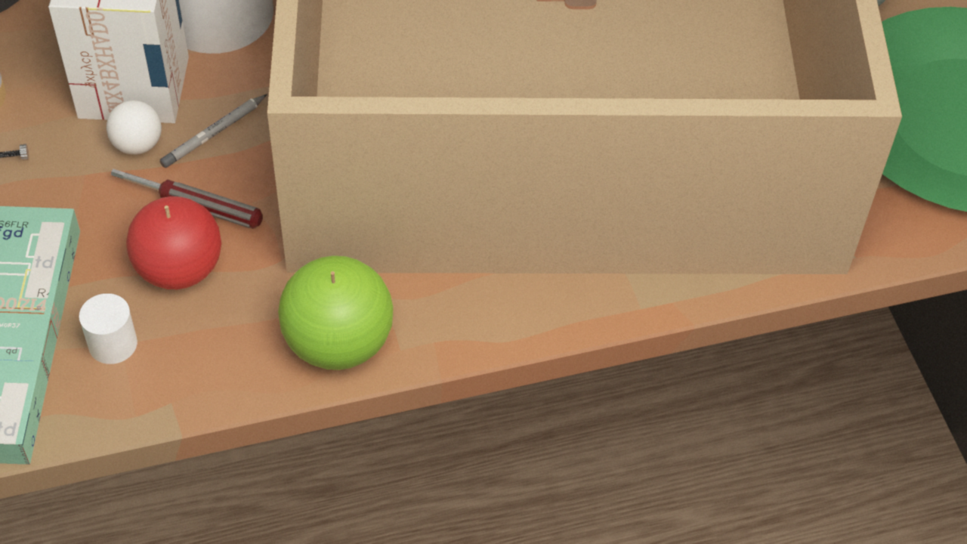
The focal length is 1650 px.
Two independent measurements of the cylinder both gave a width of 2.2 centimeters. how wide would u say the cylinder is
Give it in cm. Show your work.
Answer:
Actual size = 2.2 cm (from the question)
There's nothing to calculate: the width is 2.2 cm.
